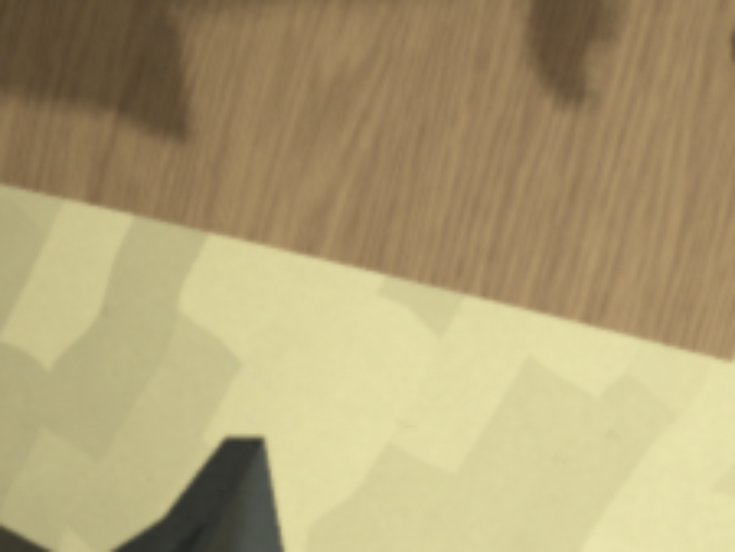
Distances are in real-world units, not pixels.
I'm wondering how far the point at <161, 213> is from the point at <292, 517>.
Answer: 10.1 cm.
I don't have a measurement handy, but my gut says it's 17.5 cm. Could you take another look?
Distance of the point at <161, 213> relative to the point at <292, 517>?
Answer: 10.1 cm.
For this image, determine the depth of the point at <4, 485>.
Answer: 30.1 cm.
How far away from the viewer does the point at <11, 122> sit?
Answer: 28.6 cm.
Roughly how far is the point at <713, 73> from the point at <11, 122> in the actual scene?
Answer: 21.3 cm.
